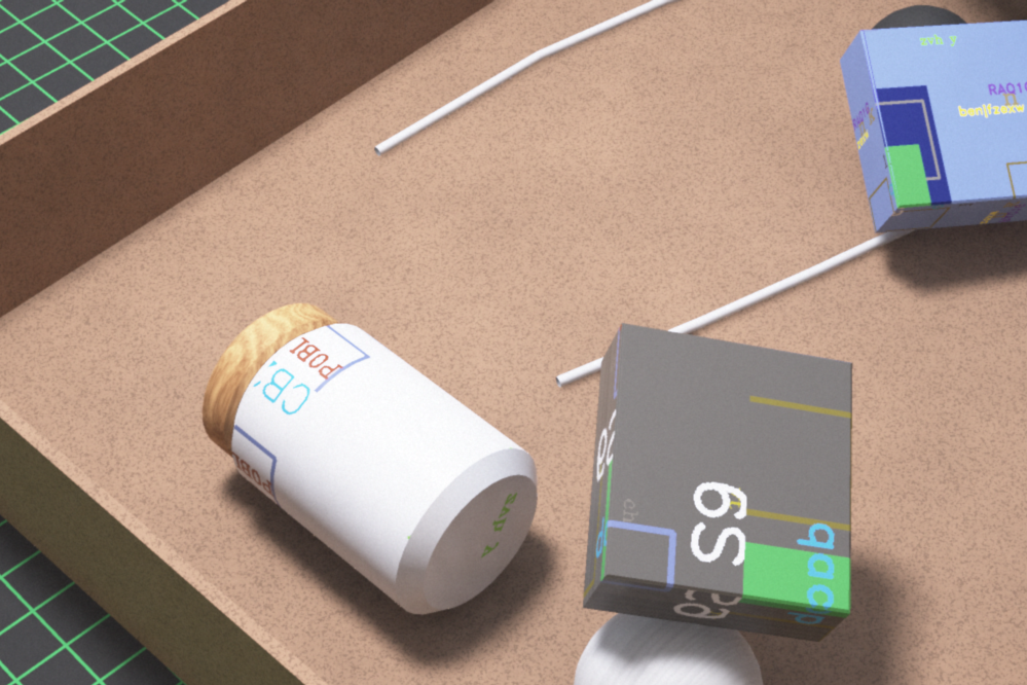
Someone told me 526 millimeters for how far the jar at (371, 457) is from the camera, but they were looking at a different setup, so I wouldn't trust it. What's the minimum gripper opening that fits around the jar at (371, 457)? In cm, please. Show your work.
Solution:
Distance from the camera ~ 60.8 cm
Edge pixels: (310, 532), (426, 377)
Apparent span = sqrt((426 - 310)**2 + (532 - 377)**2) = 194 px
Focal length ~ 1910 px
Actual span = distance from the camera * apparent span / focal length = 60.8 * 194 / 1910 = 6.2 cm
